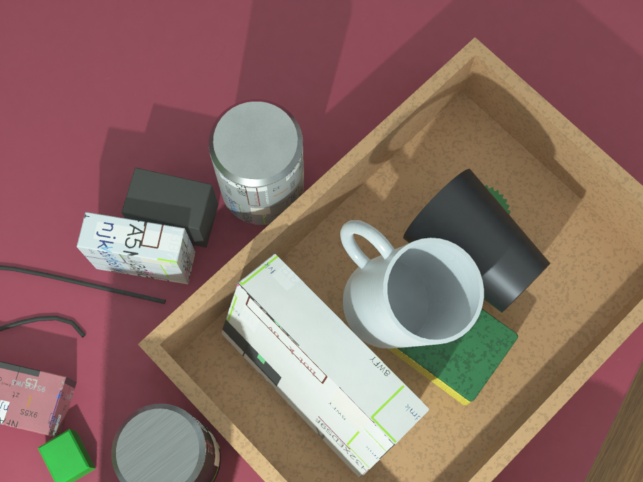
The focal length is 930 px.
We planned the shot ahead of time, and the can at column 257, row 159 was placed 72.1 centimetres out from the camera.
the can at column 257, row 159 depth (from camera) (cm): 72.1
